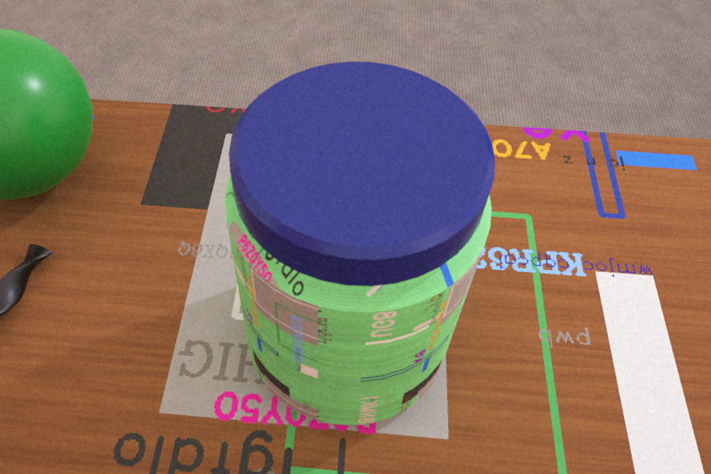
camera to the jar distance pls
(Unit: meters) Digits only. 0.145
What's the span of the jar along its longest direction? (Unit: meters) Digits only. 0.113
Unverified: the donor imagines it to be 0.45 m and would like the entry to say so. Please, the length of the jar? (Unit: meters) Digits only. 0.113
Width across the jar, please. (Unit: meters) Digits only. 0.063
